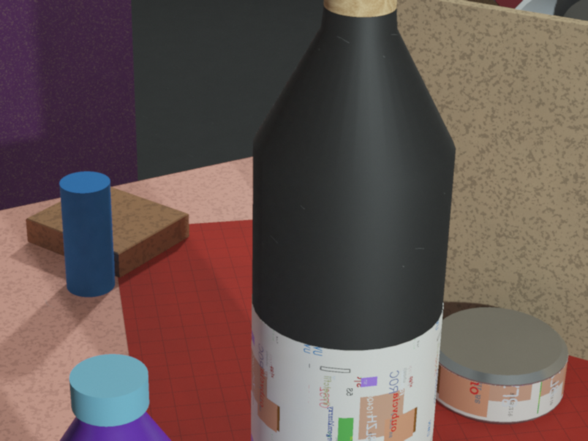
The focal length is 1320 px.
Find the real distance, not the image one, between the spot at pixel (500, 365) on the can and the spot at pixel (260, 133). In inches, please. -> About 11 in.
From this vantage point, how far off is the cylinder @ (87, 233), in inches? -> It's roughly 34.9 in from the lens.
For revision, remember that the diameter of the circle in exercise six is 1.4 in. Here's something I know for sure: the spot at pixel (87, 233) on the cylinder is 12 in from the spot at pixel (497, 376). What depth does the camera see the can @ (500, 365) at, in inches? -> Depth: 31.8 in.
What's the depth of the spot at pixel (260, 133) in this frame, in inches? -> It's 23.1 in away.
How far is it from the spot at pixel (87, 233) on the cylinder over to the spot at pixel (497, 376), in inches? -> 12 in, going by the figure you gave.
